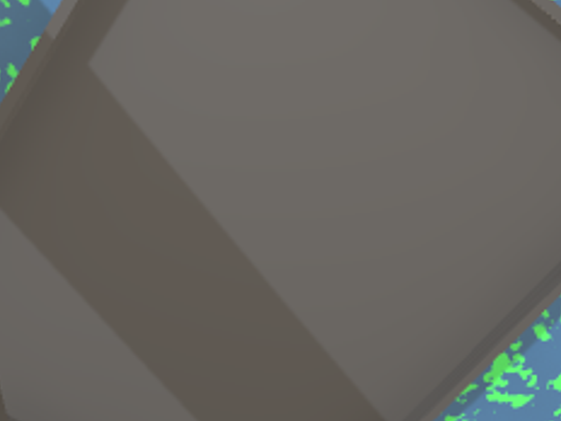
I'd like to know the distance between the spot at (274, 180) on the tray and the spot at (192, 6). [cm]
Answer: approx. 6 centimeters
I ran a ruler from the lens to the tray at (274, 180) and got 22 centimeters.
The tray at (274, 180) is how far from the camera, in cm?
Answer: 22 centimeters
